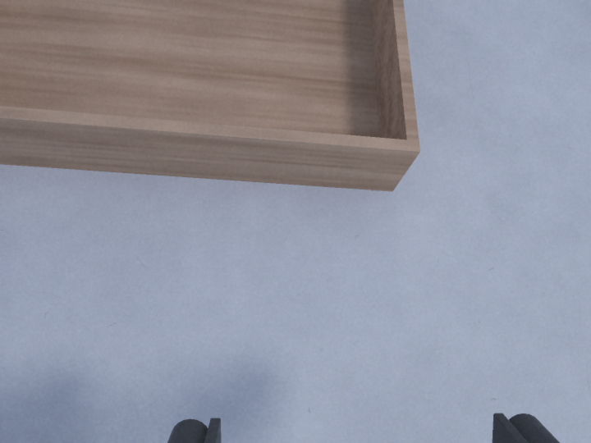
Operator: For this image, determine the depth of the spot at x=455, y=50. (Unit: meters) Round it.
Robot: 0.3 metres
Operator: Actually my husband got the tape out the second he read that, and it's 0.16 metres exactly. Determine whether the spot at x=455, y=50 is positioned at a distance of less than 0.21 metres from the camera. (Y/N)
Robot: Y
